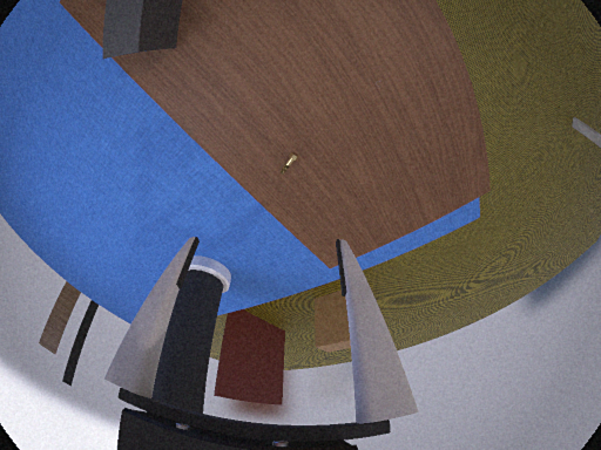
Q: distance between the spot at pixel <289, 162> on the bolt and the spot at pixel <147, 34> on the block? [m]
0.175 metres.
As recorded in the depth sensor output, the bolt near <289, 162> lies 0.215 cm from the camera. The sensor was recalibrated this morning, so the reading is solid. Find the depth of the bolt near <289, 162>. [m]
Roughly 0.215 metres. The 0.215 cm figure must have the wrong number or unit.
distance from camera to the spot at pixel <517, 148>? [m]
0.883 metres.
